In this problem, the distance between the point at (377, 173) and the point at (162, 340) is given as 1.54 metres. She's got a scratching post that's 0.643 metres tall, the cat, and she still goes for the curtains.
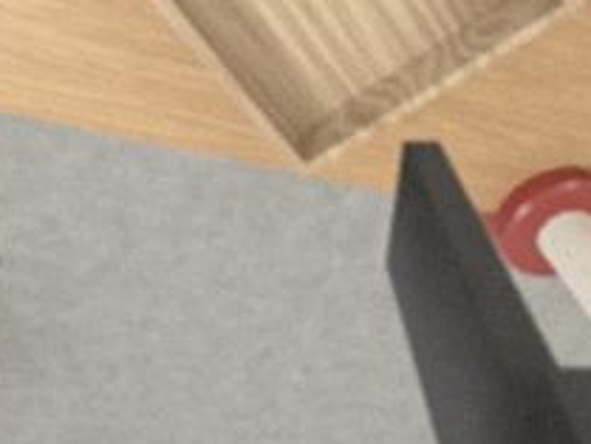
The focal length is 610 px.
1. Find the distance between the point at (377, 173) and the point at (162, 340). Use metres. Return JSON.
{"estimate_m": 1.54}
